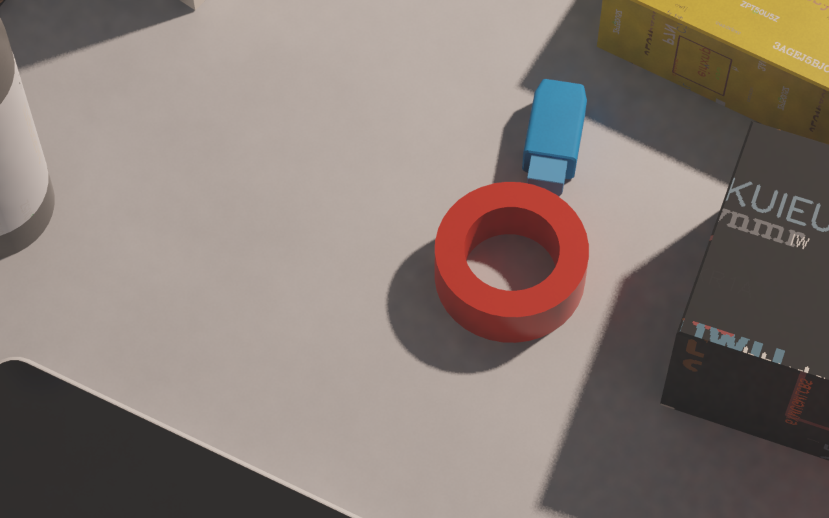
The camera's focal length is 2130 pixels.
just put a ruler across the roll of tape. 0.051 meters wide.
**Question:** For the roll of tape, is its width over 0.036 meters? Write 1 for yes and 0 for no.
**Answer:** 1

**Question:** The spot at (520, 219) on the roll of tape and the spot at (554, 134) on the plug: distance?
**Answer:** ~0.034 meters.

